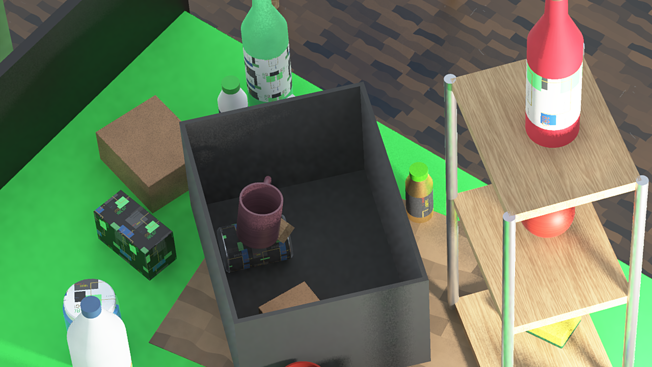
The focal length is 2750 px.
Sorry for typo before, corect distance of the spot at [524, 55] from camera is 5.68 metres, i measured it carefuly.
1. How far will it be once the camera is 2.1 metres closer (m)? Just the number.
3.58
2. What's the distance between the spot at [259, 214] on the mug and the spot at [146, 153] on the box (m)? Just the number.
0.32
